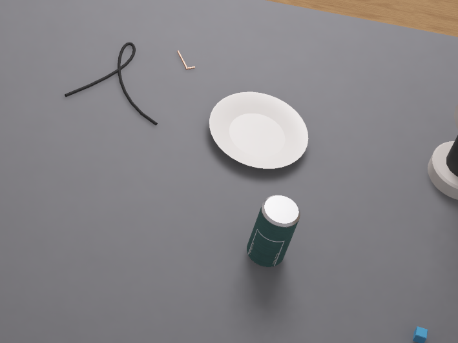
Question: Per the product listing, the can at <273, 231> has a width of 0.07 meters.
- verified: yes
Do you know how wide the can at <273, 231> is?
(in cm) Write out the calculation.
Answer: Real size = 7.0 cm (as stated)
Answer: 7.0 cm
